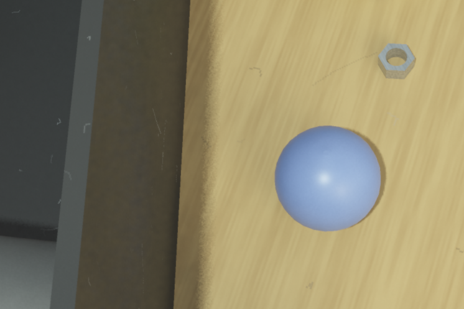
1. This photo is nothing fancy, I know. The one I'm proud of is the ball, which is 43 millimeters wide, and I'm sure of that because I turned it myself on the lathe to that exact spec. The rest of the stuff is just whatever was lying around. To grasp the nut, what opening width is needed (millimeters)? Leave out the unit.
16
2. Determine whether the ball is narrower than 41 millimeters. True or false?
false
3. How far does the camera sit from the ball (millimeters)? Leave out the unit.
541
